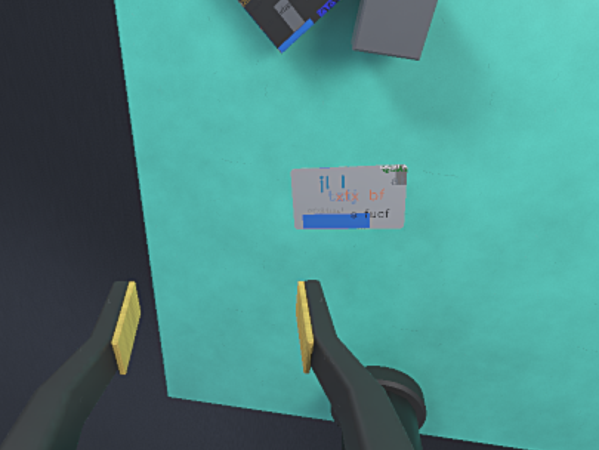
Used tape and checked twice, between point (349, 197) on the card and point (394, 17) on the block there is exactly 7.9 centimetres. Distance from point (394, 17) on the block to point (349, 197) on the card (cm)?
7.9 cm
